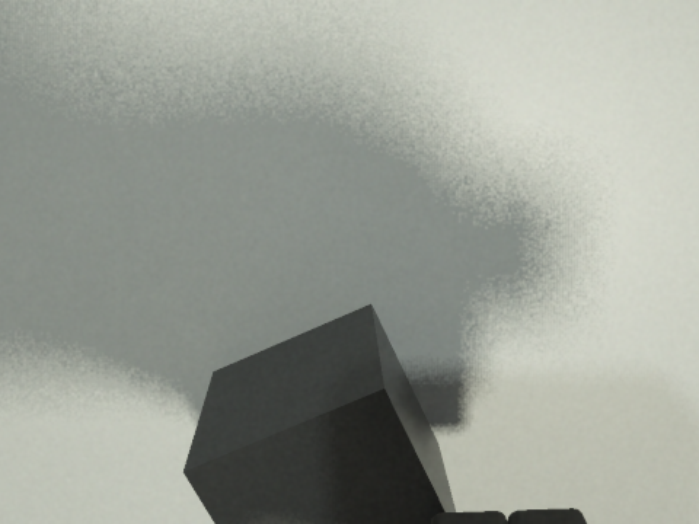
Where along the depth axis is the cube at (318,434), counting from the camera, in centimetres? 10.9
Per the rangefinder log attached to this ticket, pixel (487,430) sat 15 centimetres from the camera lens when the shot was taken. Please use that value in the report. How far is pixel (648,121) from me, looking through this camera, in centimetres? 13.2
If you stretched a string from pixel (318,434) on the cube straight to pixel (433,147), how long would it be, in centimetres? 5.2
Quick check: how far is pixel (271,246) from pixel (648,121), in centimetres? 6.8
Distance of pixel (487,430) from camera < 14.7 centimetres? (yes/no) no
